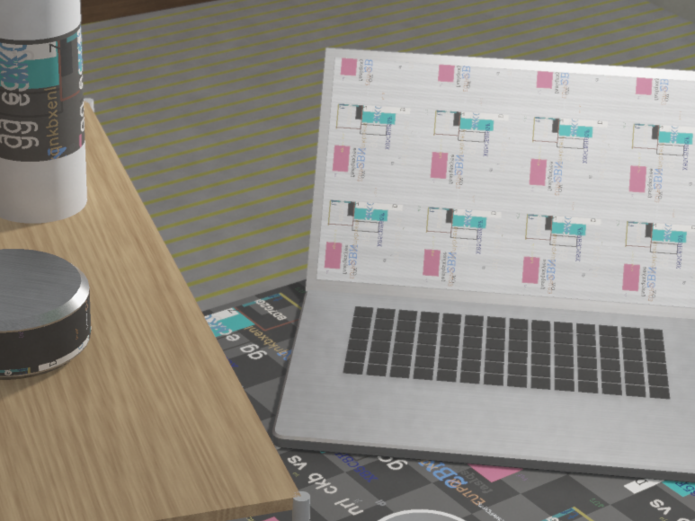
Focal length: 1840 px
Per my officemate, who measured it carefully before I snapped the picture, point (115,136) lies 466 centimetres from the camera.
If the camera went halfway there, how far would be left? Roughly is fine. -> 233 centimetres
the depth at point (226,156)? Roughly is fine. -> 457 centimetres
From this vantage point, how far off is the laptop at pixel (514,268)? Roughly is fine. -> 181 centimetres
